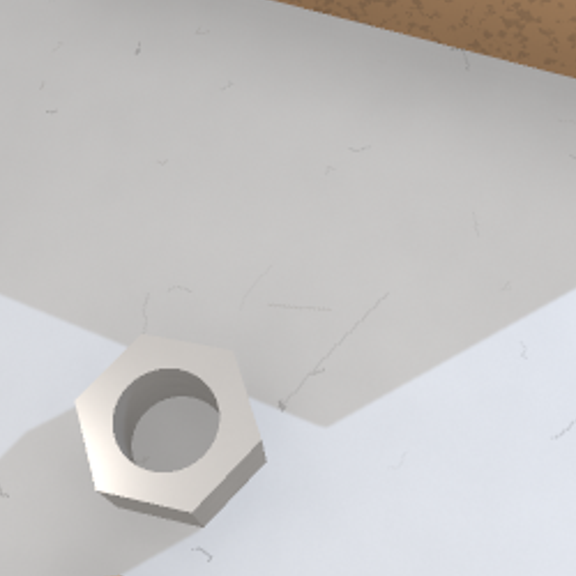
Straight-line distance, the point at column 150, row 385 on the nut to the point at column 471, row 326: 80 mm.
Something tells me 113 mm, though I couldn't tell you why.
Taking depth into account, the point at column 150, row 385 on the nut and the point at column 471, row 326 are 80 mm apart.
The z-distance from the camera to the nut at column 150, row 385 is 187 mm.
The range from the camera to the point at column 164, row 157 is 230 mm.
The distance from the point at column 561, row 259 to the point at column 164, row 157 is 108 mm.
